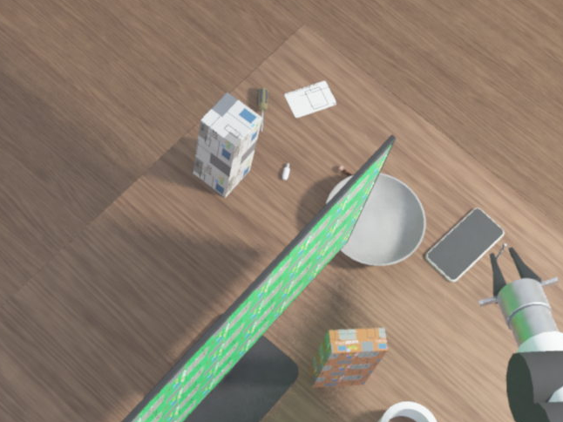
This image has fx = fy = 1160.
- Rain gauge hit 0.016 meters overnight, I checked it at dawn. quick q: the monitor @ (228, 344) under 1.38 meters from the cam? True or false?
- false
